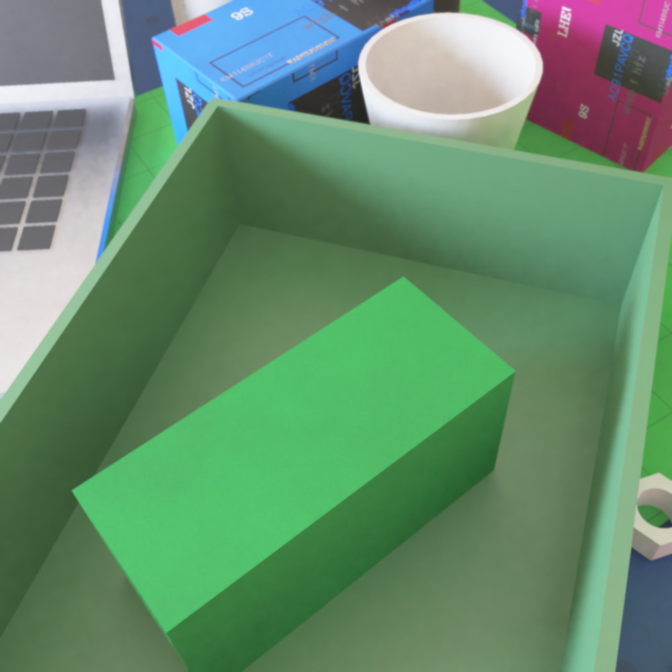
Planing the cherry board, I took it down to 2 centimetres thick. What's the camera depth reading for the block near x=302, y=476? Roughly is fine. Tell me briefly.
Around 25 centimetres.

